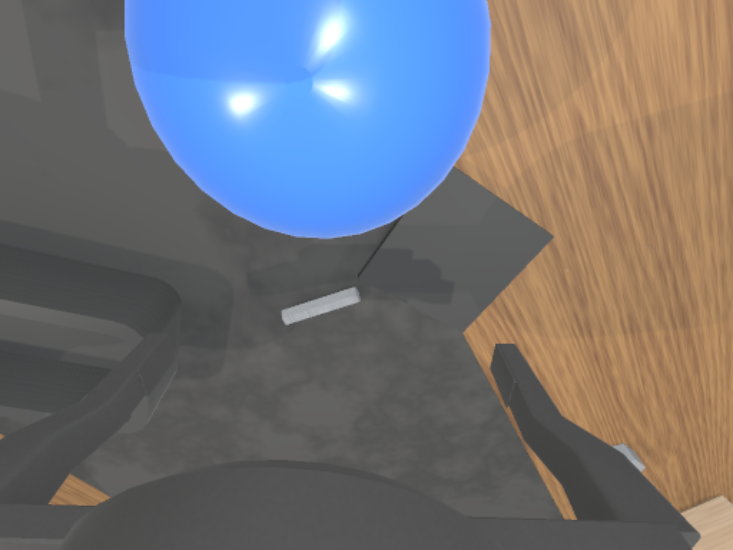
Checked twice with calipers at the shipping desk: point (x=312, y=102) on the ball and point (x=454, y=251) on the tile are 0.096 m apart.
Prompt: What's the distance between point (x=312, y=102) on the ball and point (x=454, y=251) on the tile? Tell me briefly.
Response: According to the information above, 0.096 m.

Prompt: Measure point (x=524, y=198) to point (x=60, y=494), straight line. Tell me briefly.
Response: 0.292 m

